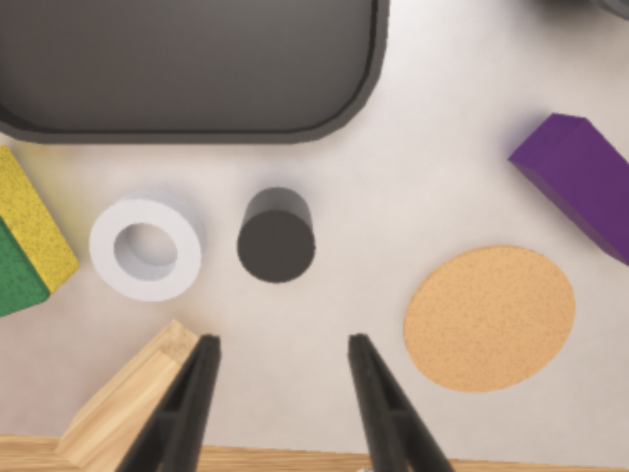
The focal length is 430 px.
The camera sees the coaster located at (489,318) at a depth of 10 inches.
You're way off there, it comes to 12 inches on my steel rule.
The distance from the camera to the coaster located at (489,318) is 12 inches.
